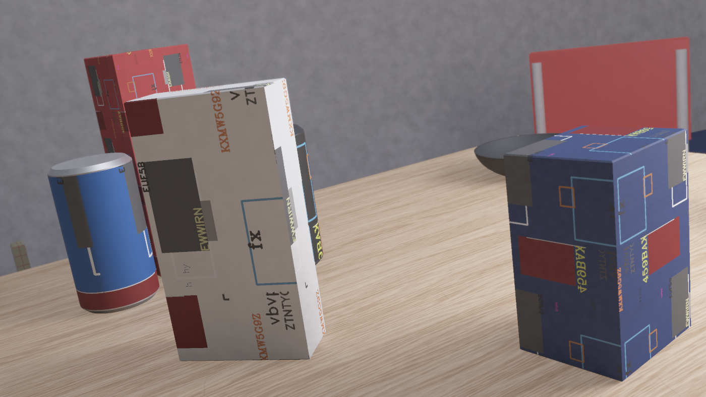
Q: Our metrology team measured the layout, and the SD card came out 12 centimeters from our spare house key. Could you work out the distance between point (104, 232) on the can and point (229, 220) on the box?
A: around 17.2 centimeters
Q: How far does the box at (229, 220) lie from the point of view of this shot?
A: around 43.8 centimeters
